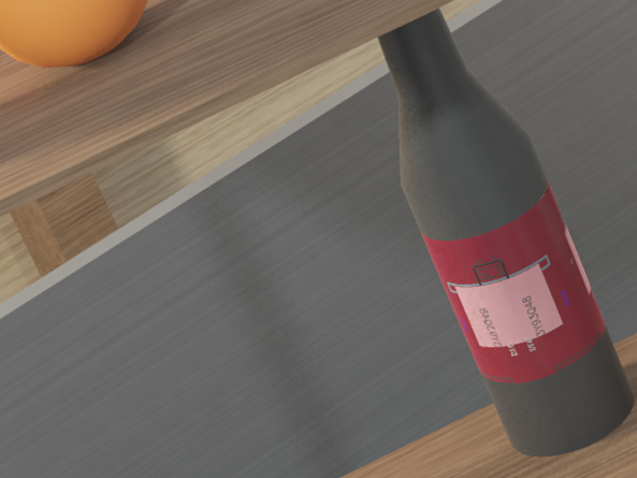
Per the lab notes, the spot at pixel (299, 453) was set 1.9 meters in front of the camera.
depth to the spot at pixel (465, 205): 1.23 meters.
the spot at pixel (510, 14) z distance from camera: 1.92 meters.
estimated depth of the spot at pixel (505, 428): 1.3 meters.
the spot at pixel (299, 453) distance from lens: 1.9 meters.
